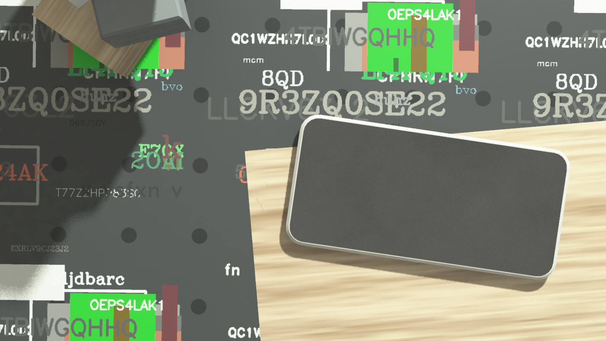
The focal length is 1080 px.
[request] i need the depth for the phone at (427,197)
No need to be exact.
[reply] Approximately 58 centimetres.
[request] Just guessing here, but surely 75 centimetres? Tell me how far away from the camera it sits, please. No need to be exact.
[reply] Close to 58 centimetres.
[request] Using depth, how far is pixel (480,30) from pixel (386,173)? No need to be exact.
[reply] approx 9 centimetres
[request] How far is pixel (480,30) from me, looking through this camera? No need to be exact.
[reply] About 59 centimetres.
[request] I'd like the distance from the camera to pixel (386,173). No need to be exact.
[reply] Its depth is about 58 centimetres.
